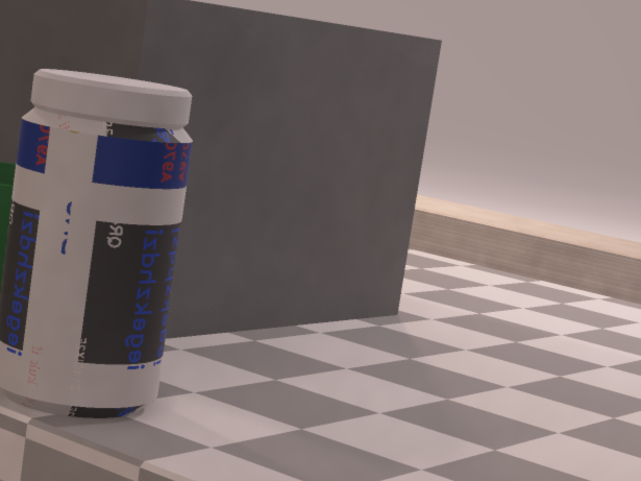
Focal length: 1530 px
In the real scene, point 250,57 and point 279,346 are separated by 0.151 metres, point to point.
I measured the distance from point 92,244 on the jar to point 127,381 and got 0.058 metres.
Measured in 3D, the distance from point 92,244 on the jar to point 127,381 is 0.058 metres.
